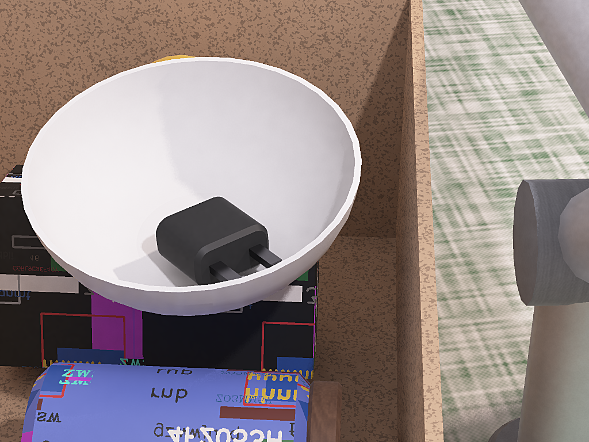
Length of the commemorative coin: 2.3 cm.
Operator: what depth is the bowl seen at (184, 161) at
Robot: 74 cm
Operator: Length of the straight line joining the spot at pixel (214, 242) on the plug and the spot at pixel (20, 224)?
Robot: 13 cm
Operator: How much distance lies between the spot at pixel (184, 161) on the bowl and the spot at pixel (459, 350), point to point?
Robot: 19 cm
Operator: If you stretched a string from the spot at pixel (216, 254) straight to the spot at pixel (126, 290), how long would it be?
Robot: 6 cm
